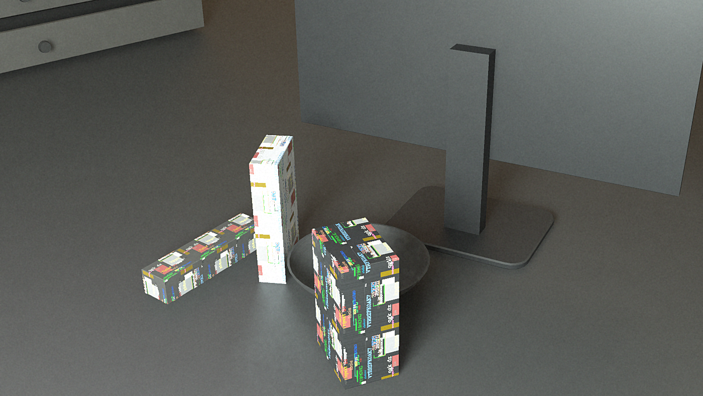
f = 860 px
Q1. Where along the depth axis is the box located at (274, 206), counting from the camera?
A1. 1102 millimetres

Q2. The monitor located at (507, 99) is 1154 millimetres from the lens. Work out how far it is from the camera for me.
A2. 1154 millimetres

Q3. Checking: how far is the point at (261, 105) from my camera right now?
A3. 1720 millimetres

